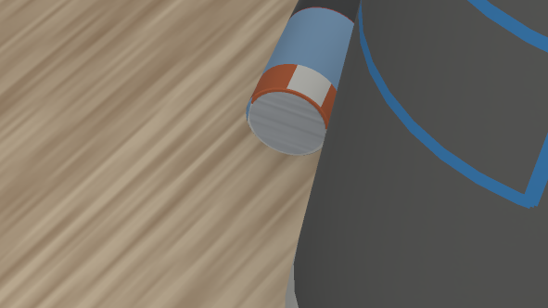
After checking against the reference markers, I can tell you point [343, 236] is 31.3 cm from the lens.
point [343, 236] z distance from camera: 31.3 cm
